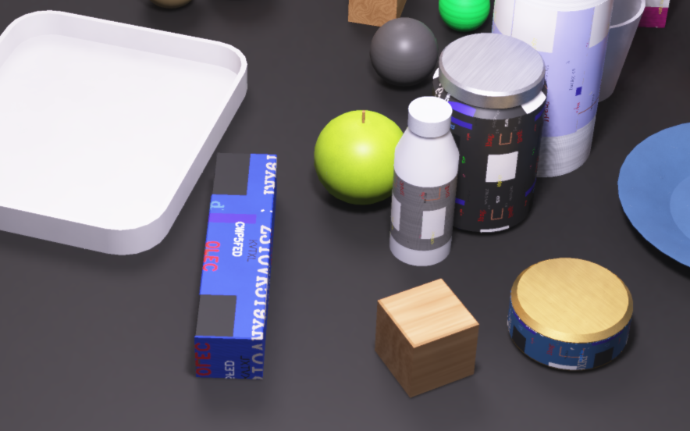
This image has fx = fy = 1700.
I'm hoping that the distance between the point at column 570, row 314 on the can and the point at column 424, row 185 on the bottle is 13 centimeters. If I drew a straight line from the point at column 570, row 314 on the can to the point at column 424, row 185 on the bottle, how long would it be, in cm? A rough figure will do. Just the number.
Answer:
14
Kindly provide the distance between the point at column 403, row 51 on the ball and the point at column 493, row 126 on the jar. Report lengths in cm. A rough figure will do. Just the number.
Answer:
19
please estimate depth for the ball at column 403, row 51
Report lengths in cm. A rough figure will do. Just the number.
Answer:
137
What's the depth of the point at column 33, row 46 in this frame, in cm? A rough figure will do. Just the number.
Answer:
144
